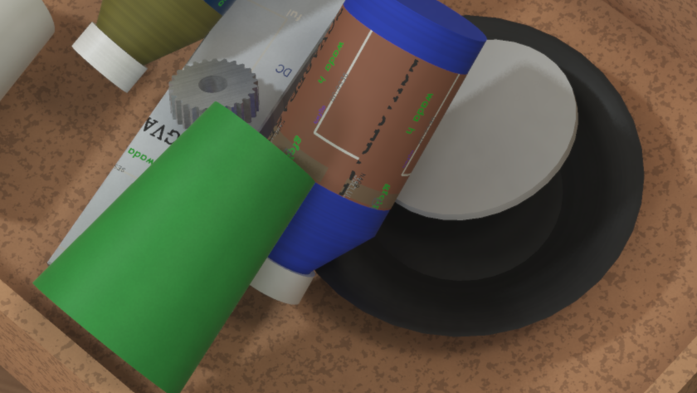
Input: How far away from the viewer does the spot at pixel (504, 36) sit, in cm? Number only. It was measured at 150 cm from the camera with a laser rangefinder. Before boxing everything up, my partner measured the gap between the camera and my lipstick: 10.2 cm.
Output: 150
